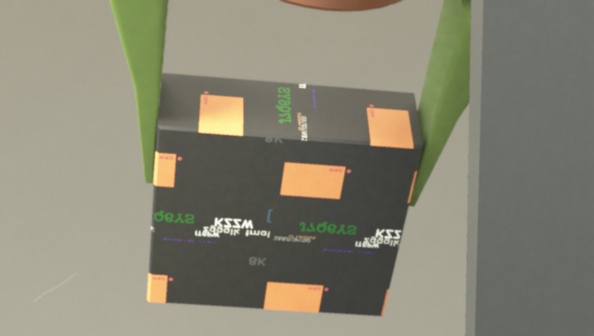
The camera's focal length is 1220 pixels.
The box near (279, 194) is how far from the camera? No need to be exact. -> approximately 0.38 metres
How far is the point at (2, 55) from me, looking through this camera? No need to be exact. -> approximately 0.86 metres
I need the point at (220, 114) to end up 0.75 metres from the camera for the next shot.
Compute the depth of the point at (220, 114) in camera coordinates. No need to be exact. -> approximately 0.37 metres
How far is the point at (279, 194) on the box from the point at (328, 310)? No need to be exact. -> approximately 0.05 metres
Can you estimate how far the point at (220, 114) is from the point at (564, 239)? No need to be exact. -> approximately 0.15 metres
